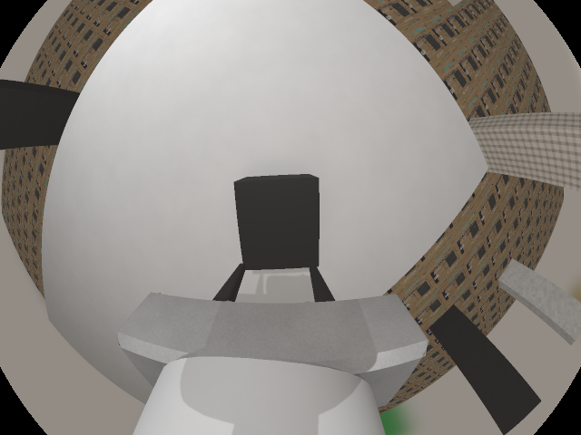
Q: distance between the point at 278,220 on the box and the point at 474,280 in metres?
2.599 m

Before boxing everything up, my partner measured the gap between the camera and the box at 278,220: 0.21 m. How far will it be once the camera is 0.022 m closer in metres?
0.188 m

